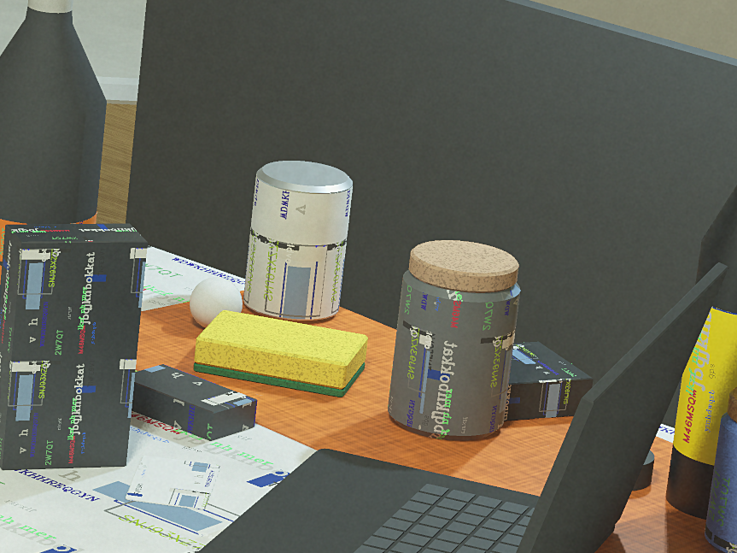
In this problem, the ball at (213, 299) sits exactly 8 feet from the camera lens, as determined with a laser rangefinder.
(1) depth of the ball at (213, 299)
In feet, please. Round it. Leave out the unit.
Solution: 8
